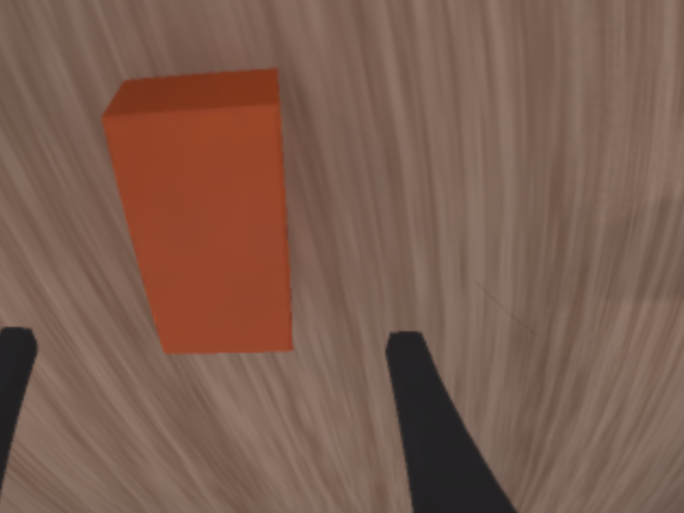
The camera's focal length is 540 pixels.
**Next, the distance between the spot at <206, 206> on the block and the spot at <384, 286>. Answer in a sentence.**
The segment joining the spot at <206, 206> on the block and the spot at <384, 286> has a length of 0.071 meters.

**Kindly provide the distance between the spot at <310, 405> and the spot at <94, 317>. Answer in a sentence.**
The vector from the spot at <310, 405> to the spot at <94, 317> has a length of 0.089 meters.

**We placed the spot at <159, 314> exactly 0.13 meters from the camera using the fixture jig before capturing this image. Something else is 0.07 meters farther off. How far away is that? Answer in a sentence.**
That comes to 0.2 meters.

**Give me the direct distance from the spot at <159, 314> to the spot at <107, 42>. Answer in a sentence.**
In the real scene, the spot at <159, 314> and the spot at <107, 42> are separated by 0.068 meters, point to point.

